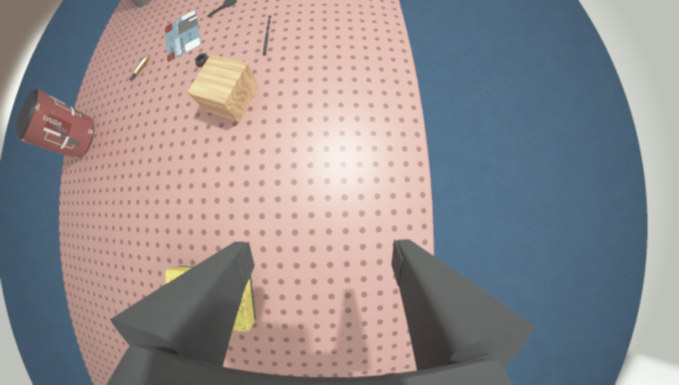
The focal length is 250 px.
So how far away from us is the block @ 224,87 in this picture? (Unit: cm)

19.1 cm

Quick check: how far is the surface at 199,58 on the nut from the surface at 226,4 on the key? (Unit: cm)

10.3 cm

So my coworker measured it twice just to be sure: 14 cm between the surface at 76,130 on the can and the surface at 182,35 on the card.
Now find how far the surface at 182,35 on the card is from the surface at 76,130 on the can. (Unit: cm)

14 cm

